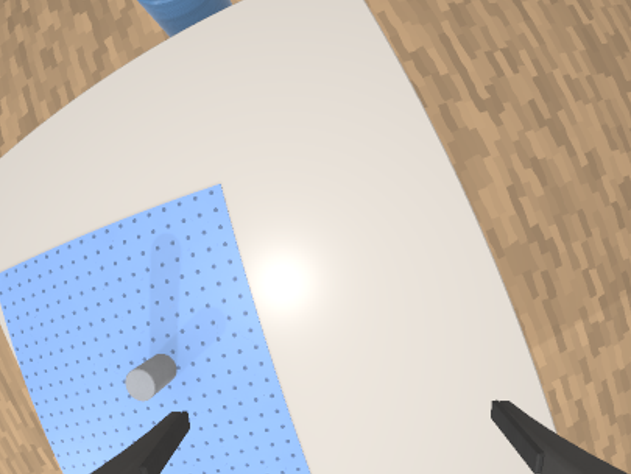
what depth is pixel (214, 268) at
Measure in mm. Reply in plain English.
The distance from the camera to pixel (214, 268) is 416 millimetres.
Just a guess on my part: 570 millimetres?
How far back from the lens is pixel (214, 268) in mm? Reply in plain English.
Pixel (214, 268) is at a depth of 416 millimetres.
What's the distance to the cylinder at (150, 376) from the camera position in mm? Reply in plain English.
In camera coordinates, the cylinder at (150, 376) has a depth of 362 millimetres.
